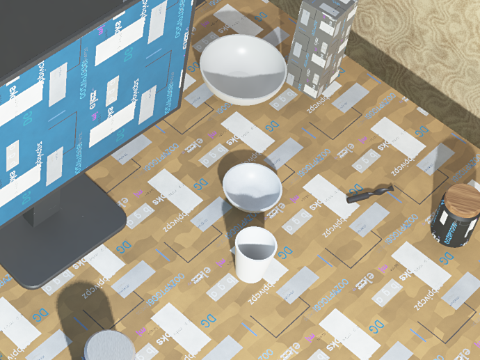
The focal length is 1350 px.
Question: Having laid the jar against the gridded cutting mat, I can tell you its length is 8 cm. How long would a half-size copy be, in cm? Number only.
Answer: 4

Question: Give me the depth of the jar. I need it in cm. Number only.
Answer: 158

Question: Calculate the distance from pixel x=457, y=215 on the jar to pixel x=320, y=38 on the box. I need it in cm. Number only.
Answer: 28

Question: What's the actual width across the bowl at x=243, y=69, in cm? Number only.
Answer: 11

